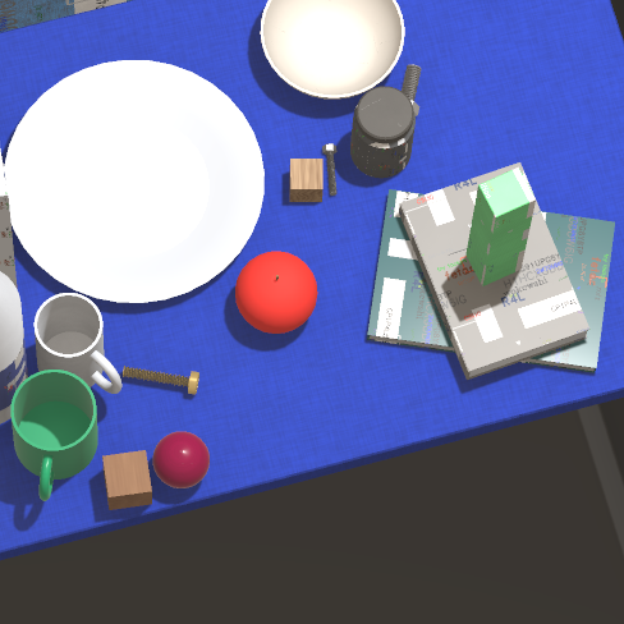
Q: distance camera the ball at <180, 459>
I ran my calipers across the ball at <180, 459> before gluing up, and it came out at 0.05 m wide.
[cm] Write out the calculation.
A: Actual span = 5.0 cm (given)
Edge pixels: (162, 478), (199, 440)
Apparent span = √((199 − 162)² + (478 − 440)²) = 53 px
Focal length ≈ 4450 px
Distance = focal length × actual span / apparent span = 4450 × 5.0 / 53 = 419.8 cm
